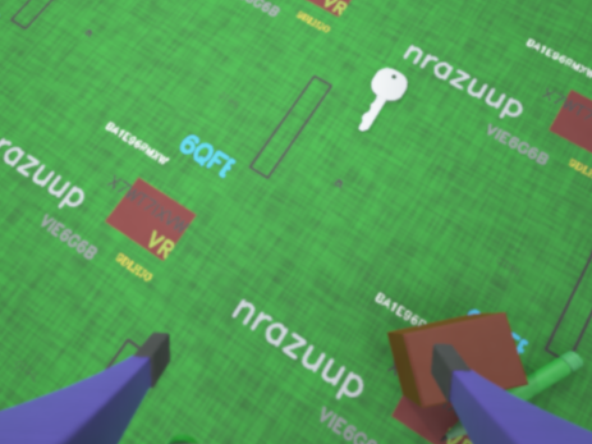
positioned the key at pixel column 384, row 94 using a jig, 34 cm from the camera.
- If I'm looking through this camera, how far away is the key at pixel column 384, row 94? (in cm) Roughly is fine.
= 34
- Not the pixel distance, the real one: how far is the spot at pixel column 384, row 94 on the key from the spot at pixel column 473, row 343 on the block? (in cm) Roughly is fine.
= 20
